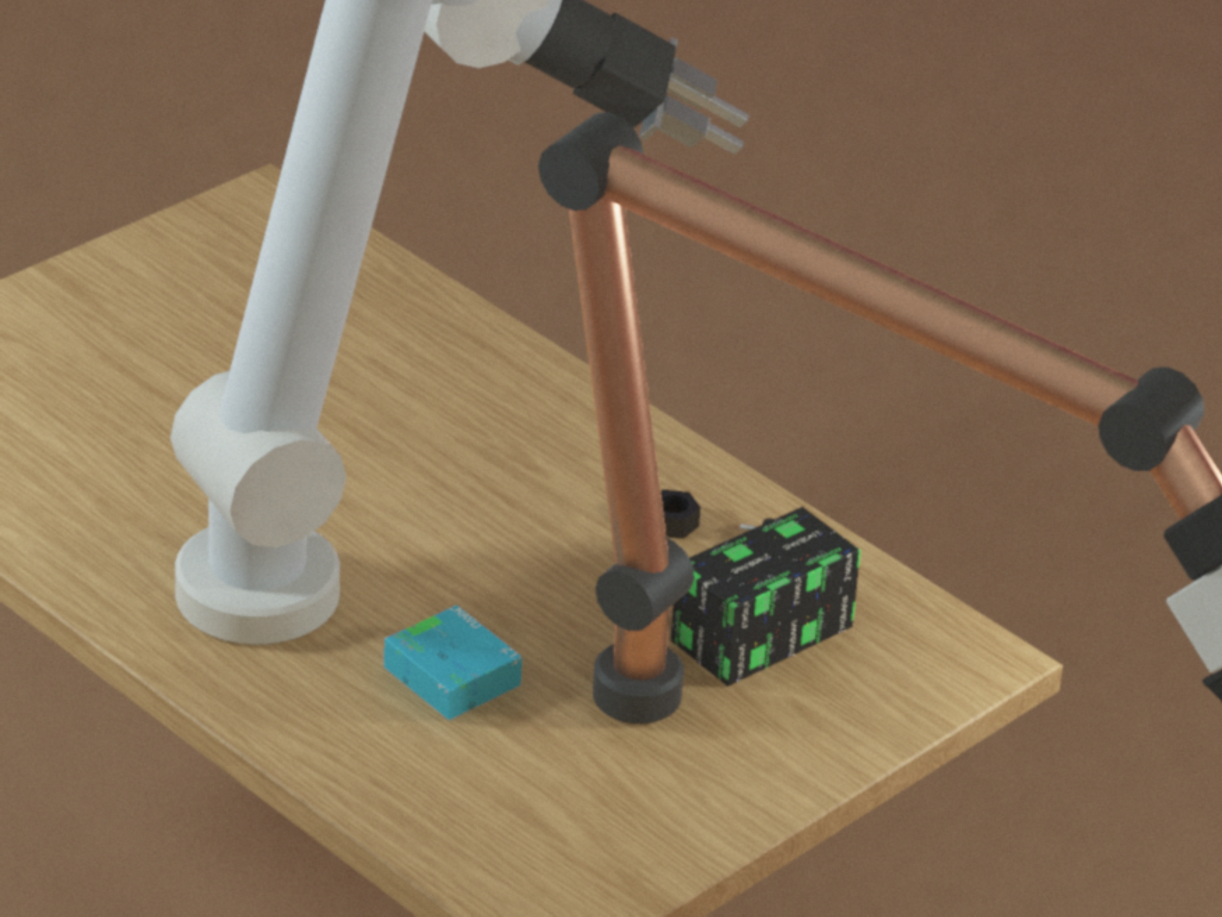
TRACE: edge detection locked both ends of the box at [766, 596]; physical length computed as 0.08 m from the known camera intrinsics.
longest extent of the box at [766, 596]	0.08 m
